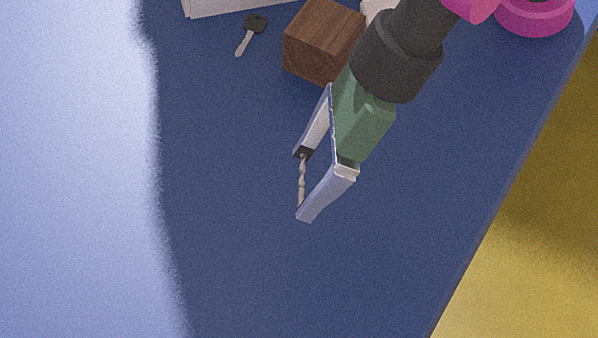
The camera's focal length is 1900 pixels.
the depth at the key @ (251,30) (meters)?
1.77
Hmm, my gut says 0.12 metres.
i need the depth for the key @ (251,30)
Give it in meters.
1.77
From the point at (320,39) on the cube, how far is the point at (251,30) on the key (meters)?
0.1
